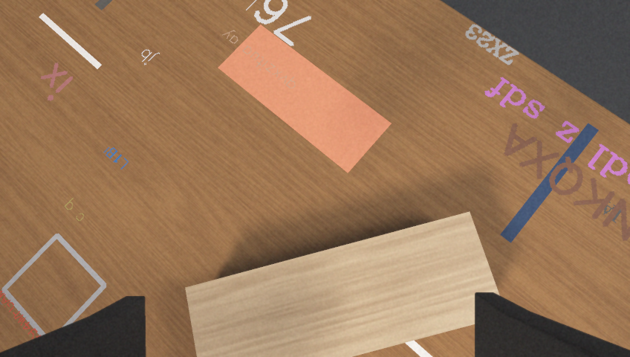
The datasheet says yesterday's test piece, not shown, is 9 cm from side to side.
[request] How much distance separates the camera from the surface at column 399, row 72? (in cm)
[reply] 29 cm
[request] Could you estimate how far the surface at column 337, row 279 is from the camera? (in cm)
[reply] 22 cm
